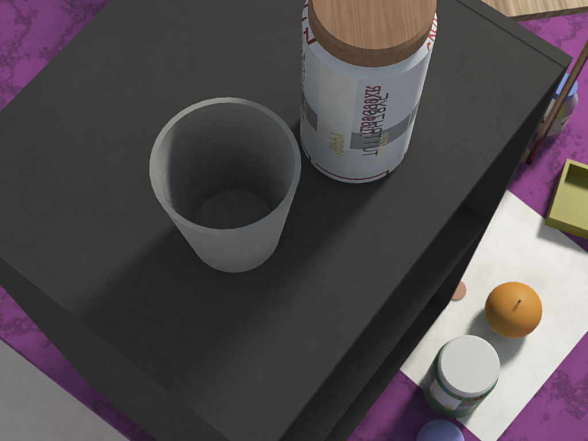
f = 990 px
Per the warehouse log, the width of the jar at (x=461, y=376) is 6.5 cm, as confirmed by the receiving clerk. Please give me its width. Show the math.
Real size = 6.5 cm (given)
No estimate is needed, so the answer is 6.5 cm.
